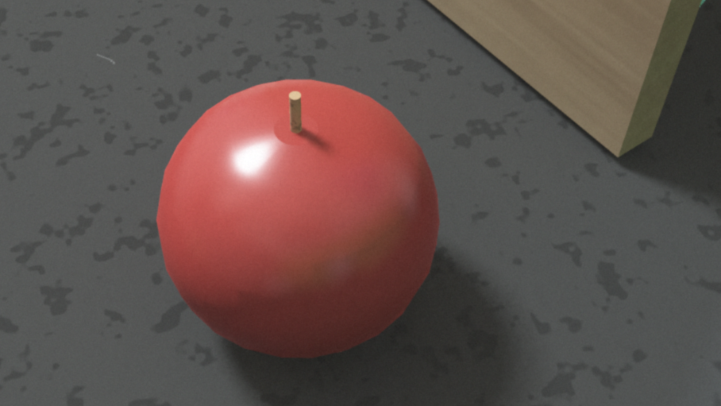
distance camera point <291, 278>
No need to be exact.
21 cm.
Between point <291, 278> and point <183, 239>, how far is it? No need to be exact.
3 cm.
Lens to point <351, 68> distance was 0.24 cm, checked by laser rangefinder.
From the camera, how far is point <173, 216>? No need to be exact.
22 cm.
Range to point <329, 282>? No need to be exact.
21 cm.
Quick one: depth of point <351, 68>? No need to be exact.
It looks closer to 32 cm, so I'd double-check that 0.24 cm.
